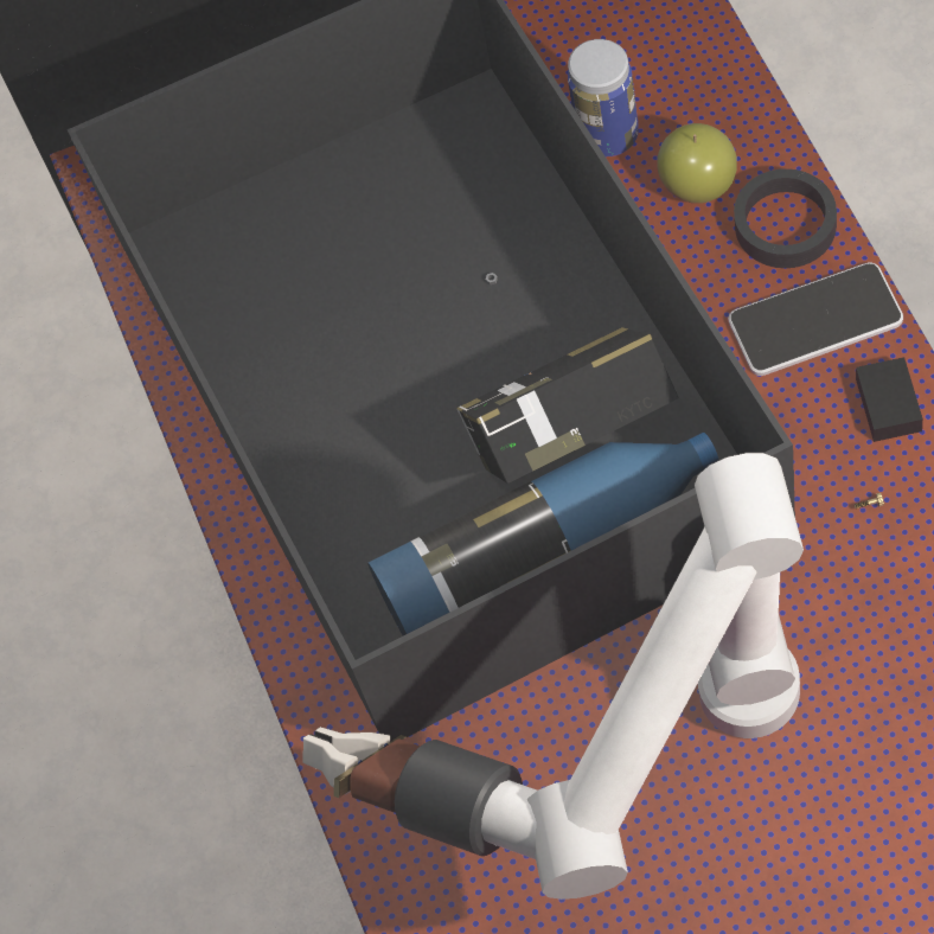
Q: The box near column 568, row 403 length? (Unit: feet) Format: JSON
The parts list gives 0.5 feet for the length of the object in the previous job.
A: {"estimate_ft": 0.6}
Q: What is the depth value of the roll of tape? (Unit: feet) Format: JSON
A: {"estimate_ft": 7.6}
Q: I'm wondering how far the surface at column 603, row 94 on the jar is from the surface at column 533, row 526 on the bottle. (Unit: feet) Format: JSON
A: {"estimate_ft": 1.5}
